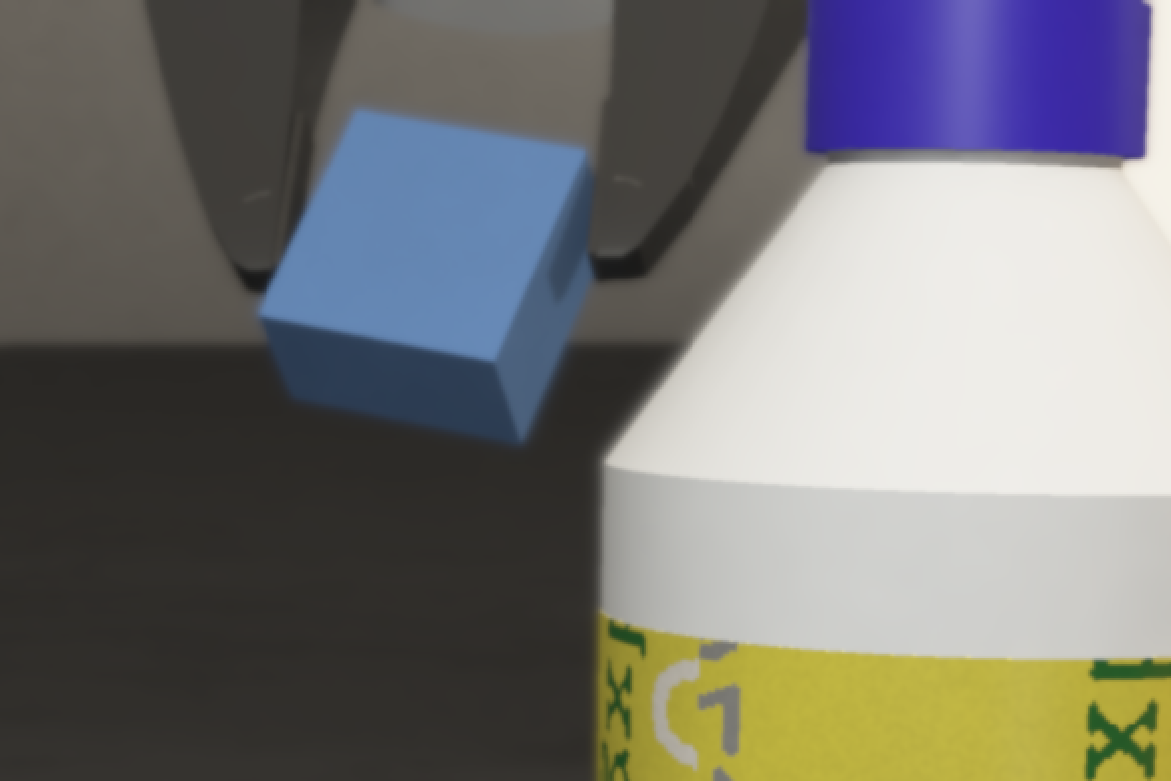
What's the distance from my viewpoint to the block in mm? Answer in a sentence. The block has a depth from the camera of 381 millimeters.
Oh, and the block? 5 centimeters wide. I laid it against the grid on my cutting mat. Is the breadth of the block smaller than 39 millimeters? Nope.
